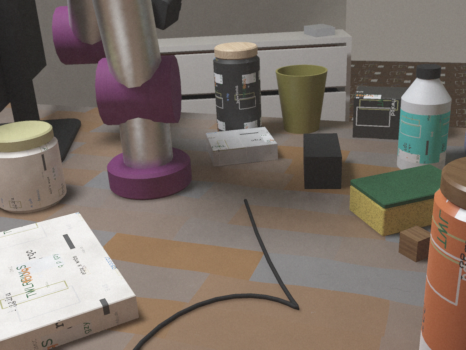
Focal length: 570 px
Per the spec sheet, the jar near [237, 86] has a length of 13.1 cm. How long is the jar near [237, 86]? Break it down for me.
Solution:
True span ≈ 13.1 cm, as given
There's nothing to calculate: the length is 13.1 cm.
